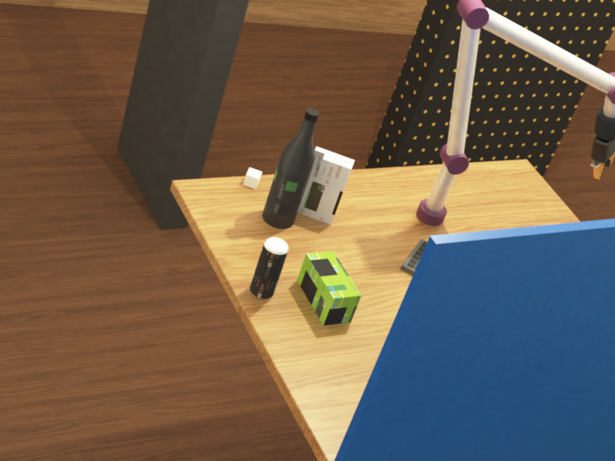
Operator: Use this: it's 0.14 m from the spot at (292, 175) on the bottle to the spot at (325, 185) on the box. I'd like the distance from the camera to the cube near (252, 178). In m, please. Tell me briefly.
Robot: 3.29 m from the camera.
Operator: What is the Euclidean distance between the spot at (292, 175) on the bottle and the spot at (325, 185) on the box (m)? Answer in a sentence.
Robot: No need to estimate: it's 0.14 m.
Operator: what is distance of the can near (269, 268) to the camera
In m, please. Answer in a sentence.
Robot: It's 2.91 m away.
